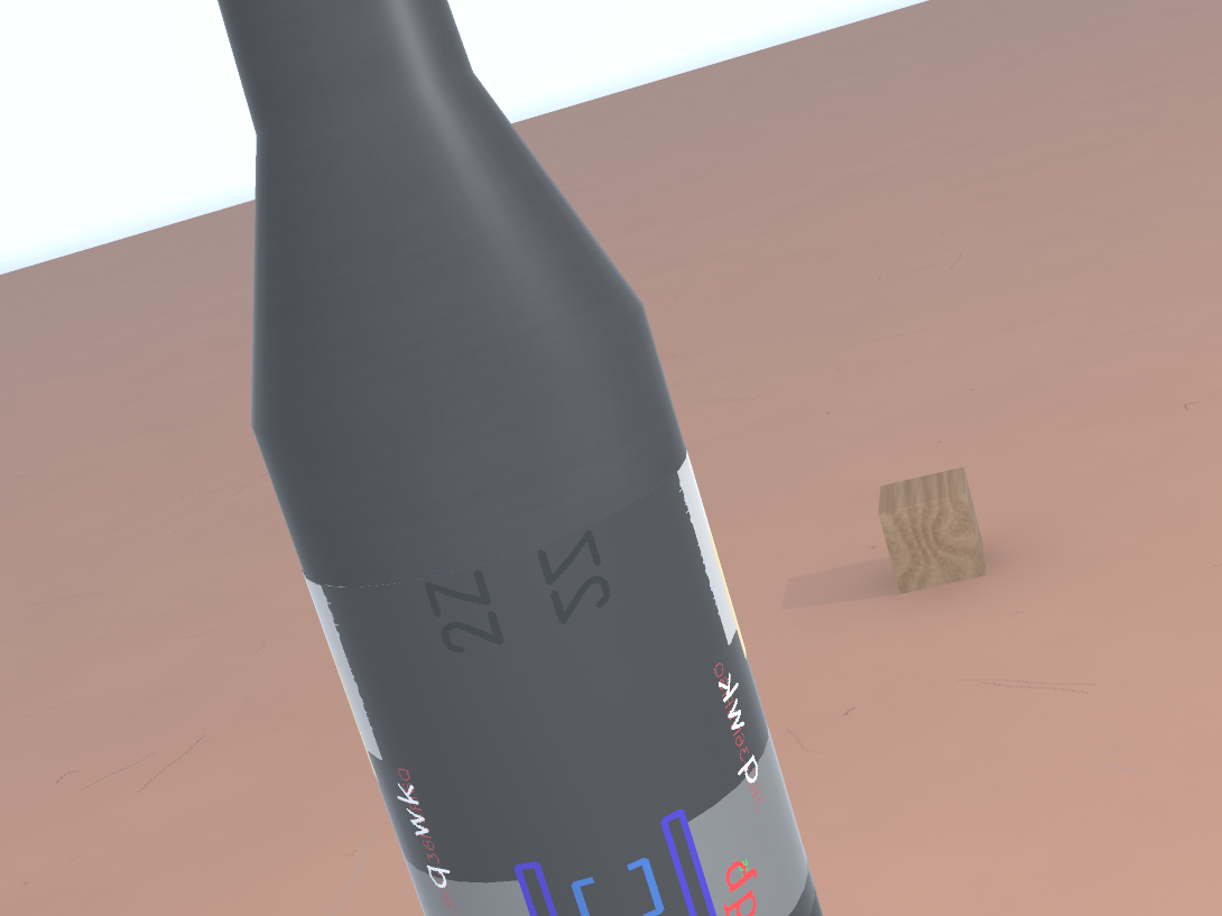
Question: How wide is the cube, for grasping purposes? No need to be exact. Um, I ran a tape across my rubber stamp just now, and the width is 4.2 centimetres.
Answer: Close to 3 centimetres.

